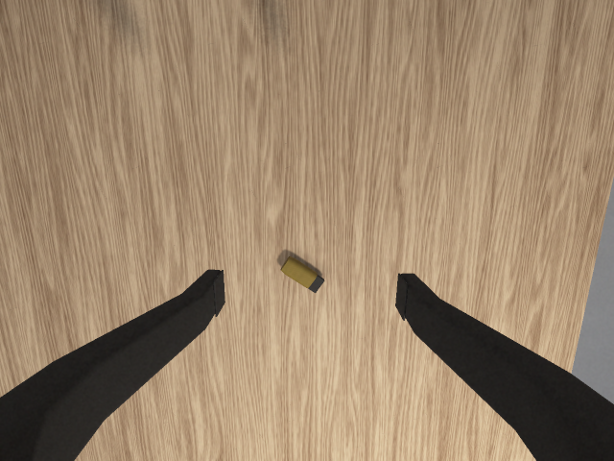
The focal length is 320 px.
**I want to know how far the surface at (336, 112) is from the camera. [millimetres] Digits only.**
308

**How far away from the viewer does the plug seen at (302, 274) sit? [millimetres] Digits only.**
331

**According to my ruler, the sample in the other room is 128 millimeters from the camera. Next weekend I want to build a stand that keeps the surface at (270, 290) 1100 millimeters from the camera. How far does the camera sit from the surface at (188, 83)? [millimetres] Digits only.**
300

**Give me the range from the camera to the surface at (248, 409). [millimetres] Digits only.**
384

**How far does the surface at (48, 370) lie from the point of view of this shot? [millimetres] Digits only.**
82

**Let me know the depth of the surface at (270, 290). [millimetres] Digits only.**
349

